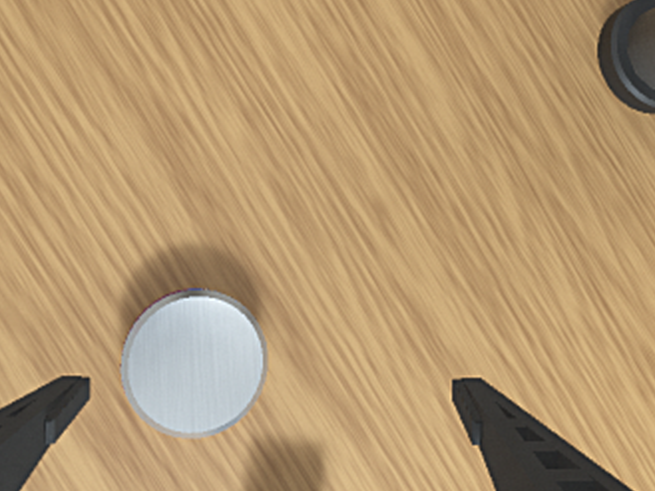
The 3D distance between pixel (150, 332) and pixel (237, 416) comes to 7.1 cm.
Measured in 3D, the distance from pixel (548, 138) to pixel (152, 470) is 35.1 cm.
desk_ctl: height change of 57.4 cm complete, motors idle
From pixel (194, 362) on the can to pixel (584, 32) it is 37.3 cm.
